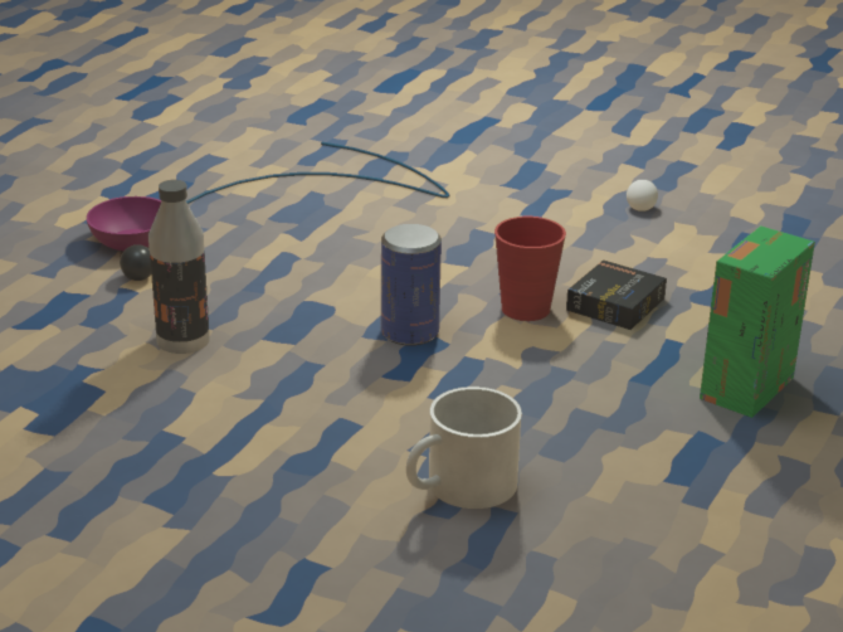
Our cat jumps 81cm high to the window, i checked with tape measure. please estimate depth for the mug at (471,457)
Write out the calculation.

True size: about 10.0 cm
Edges: (415, 444), (518, 450)
Apparent size = sqrt((518 - 415)^2 + (450 - 444)^2) = 103 px
Focal length: about 1650 px
Depth = focal length * true size / apparent size = 1650 * 10.0 / 103 = 160.2 cm
